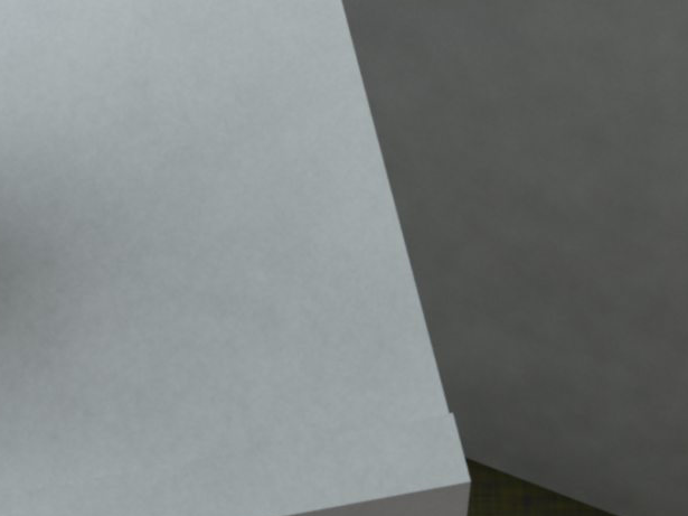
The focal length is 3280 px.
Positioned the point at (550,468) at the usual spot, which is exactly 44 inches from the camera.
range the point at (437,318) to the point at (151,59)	21.6 inches.
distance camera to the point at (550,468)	44 inches.
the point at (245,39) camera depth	20.5 inches.
